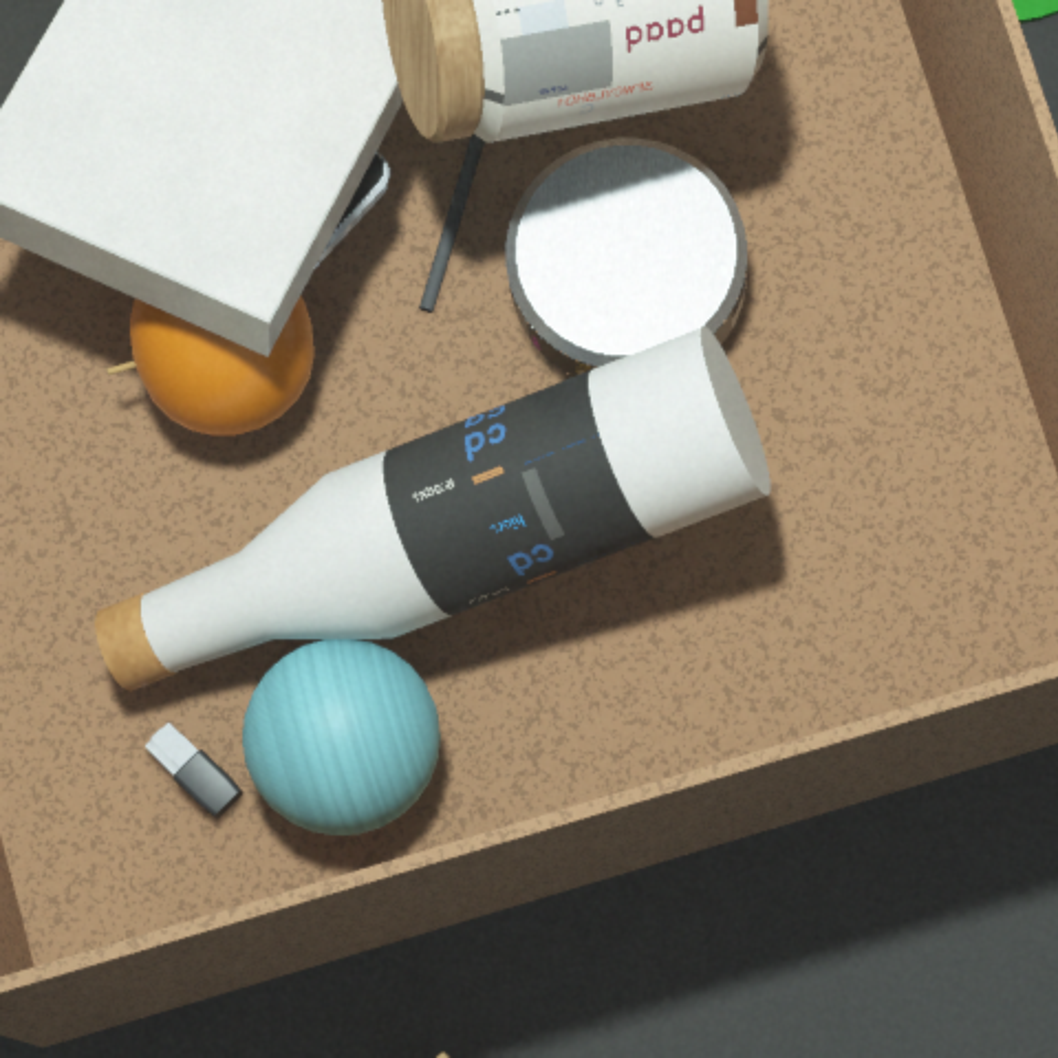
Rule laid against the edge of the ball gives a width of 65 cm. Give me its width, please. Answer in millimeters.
I think there's been a mix-up: it looks like 65 millimeters, not 65 cm.
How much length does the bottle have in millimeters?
235 millimeters.
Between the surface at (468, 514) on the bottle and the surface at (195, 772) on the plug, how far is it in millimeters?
145 millimeters.
